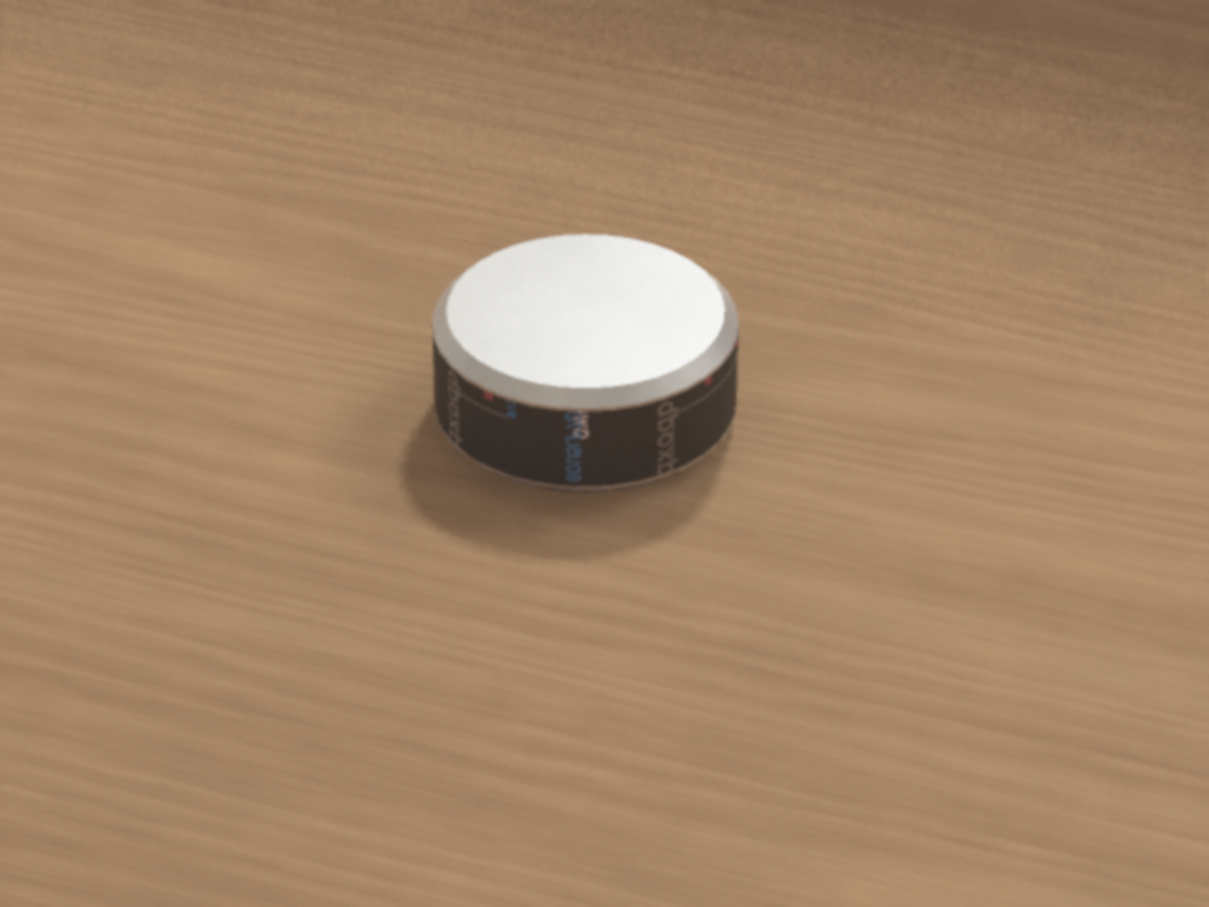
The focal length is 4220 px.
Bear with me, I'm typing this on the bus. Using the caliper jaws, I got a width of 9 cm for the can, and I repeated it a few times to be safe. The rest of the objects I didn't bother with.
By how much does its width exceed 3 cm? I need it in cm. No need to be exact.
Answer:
6 cm
